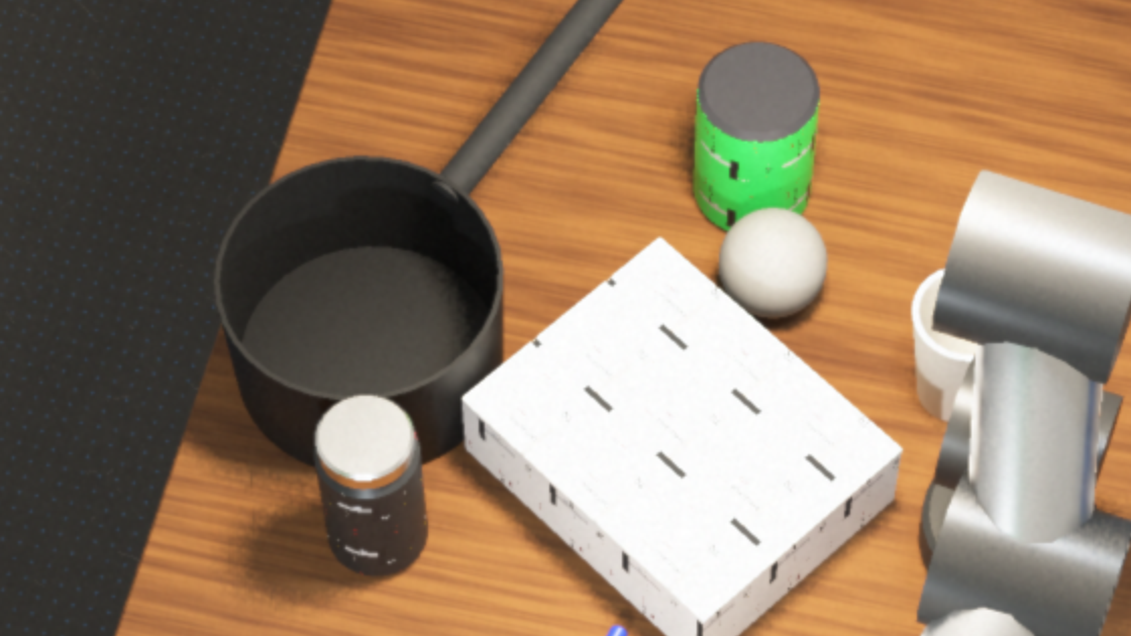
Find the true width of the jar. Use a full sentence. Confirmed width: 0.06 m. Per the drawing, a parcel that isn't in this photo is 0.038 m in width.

The jar has a width of 0.06 m.

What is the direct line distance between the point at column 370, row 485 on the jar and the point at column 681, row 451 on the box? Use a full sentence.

In the real scene, the point at column 370, row 485 on the jar and the point at column 681, row 451 on the box are separated by 0.2 m, point to point.

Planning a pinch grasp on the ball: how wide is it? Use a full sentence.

The ball has a width of 0.07 m.

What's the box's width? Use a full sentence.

The width of the box is 0.22 m.

